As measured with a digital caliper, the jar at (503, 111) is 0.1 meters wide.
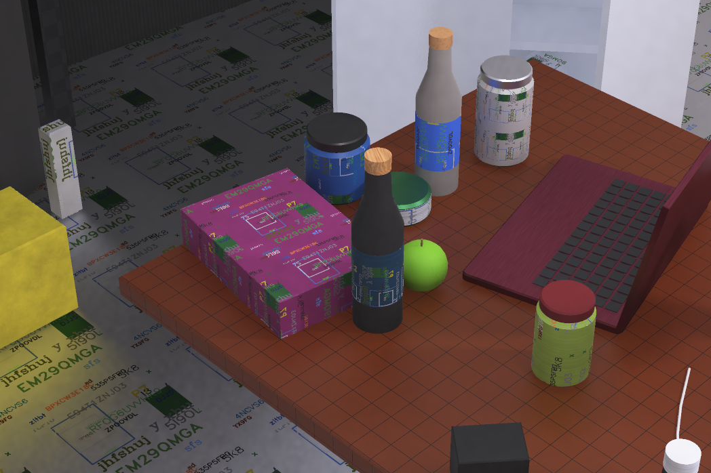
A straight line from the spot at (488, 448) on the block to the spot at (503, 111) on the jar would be 0.8 meters long.
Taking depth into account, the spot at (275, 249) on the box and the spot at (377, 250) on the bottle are 0.22 meters apart.
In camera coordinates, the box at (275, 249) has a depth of 2.26 meters.
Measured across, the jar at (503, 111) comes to 0.1 meters.
